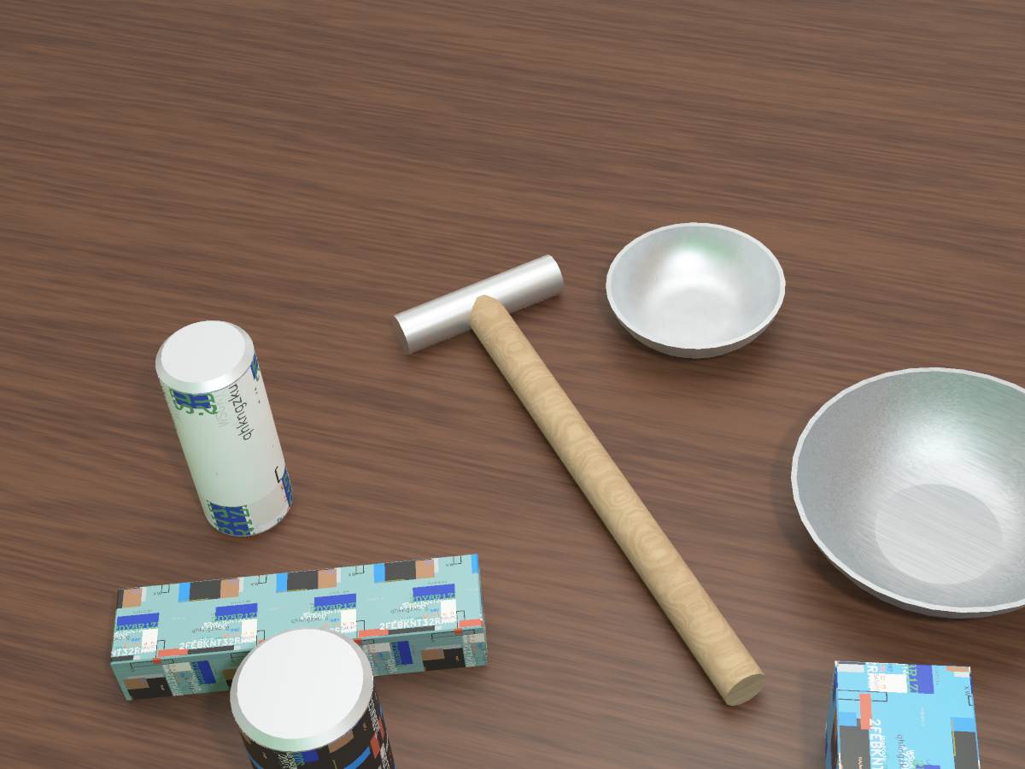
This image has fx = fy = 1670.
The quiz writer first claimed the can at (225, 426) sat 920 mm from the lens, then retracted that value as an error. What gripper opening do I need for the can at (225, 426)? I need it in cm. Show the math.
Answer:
Distance from the camera ≈ 91.5 cm
Edge pixels: (181, 441), (272, 415)
Span in the image = √((272 - 181)² + (441 - 415)²) = 95 px
Actual span = distance from the camera · span in the image / focal length = 91.5 · 95 / 1670 = 5.2 cm
